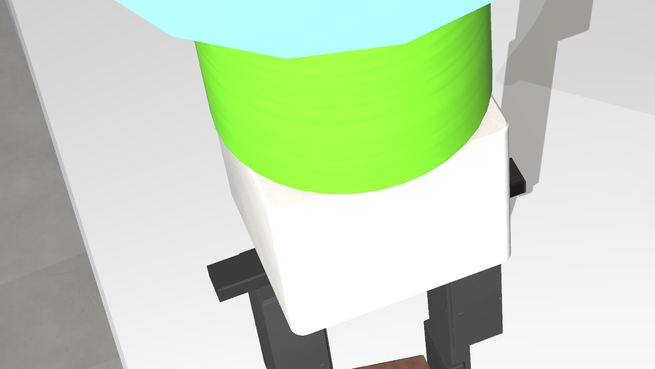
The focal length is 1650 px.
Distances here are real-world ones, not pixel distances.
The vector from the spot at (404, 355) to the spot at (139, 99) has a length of 21 centimeters.
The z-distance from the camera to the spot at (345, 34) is 33.2 centimeters.
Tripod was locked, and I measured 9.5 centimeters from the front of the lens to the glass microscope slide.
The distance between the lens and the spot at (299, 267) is 42.8 centimeters.
